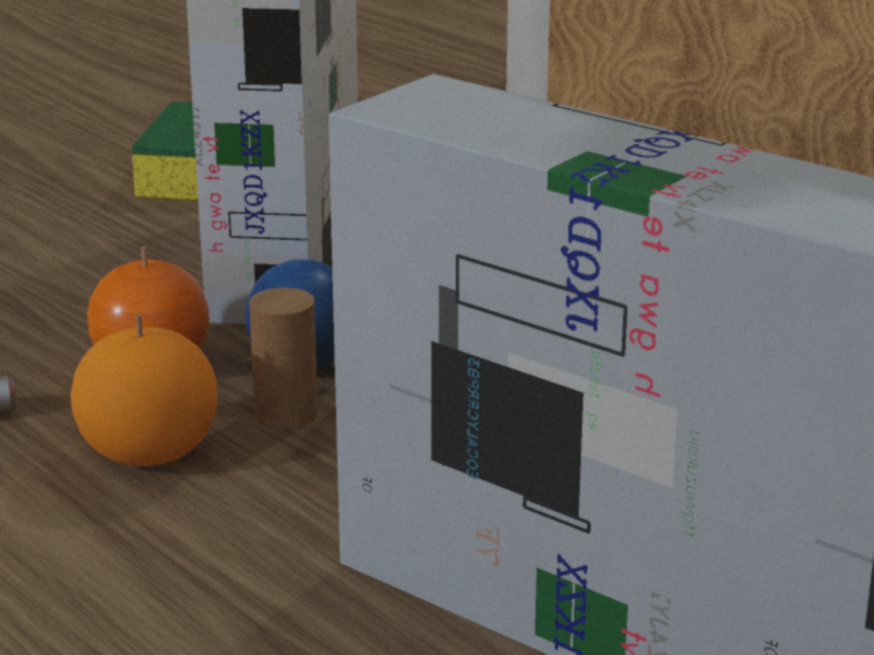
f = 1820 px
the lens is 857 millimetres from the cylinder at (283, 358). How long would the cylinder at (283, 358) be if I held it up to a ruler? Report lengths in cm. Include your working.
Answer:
Distance from the camera = 85.7 cm (given)
Endpoints: (281, 288), (285, 428)
Size in the image = sqrt((285 - 281)**2 + (428 - 288)**2) = 140 px
True size = distance from the camera * size in the image / focal length = 85.7 * 140 / 1820 = 6.6 cm
